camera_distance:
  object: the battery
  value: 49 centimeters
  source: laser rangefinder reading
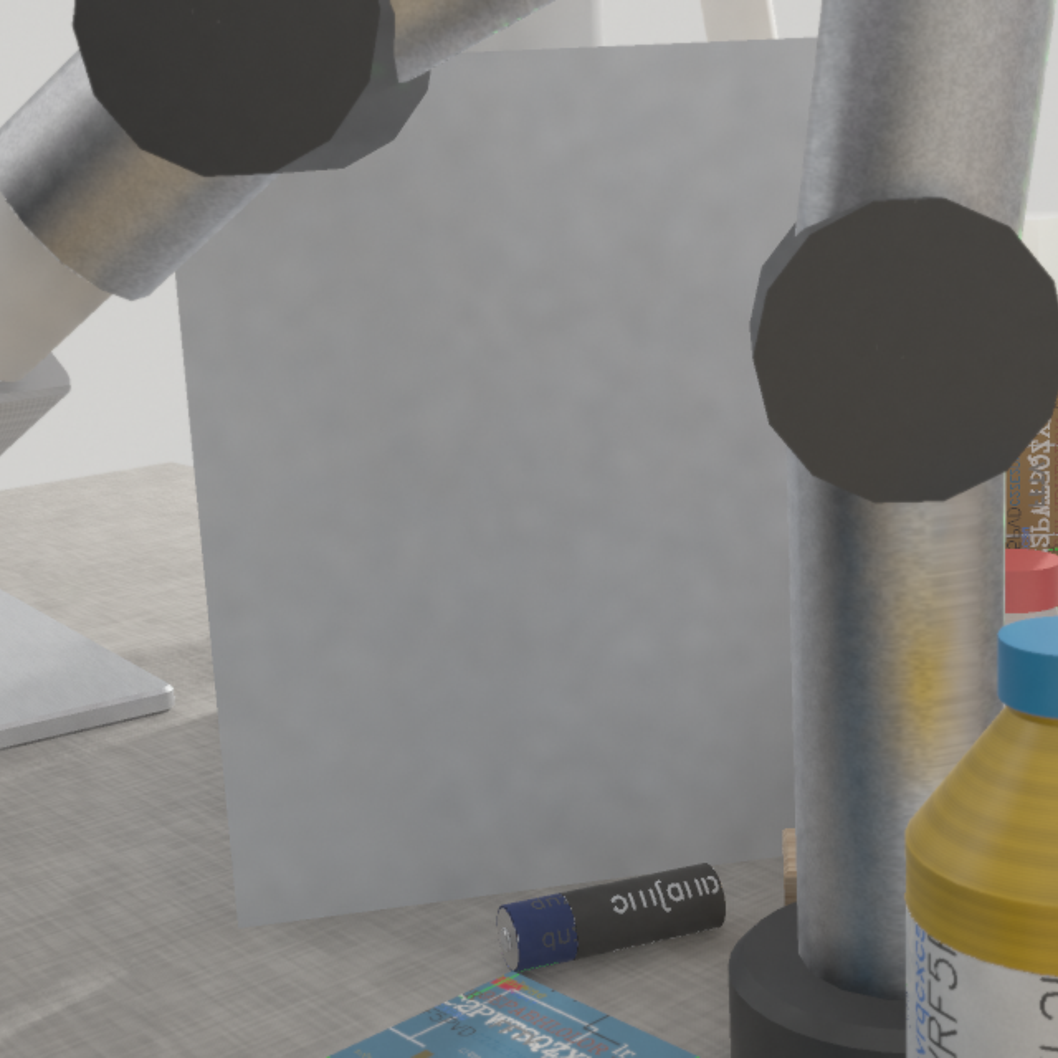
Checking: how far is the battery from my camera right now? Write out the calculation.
Distance ≈ 49.0 cm (given)
Answer: 49.0 cm
